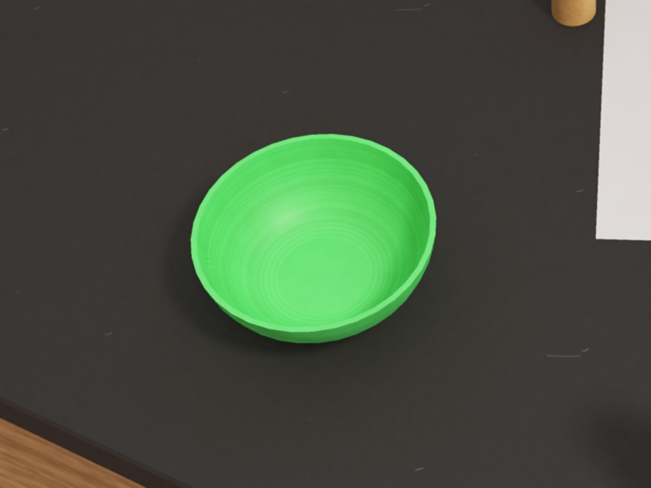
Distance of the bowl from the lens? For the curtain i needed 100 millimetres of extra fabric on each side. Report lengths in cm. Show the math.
Physical size ≈ 13.2 cm
Edges: (191, 238), (434, 238)
Apparent size = 434 - 191 = 243 px
Focal length ≈ 1520 px
Depth = focal length · physical size / apparent size = 1520 · 13.2 / 243 = 82.6 cm
